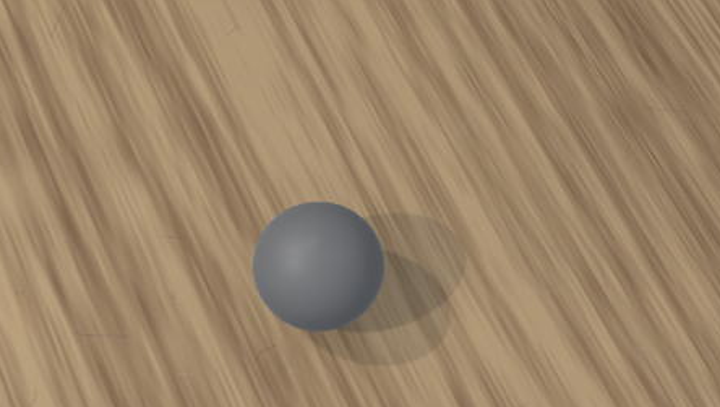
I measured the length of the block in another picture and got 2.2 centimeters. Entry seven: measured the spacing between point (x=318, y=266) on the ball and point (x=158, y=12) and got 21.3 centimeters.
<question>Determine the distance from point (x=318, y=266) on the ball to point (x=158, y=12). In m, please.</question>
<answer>0.213m</answer>
